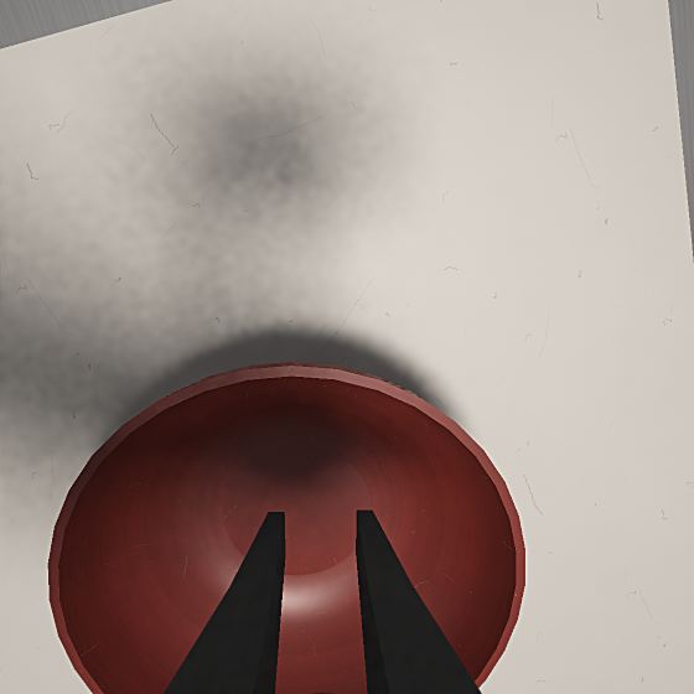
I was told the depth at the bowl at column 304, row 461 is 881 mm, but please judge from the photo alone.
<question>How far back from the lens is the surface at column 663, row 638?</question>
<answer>The surface at column 663, row 638 sits 241 mm from the camera.</answer>
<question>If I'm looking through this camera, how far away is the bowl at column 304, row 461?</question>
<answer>The distance from the camera to the bowl at column 304, row 461 is 204 mm.</answer>
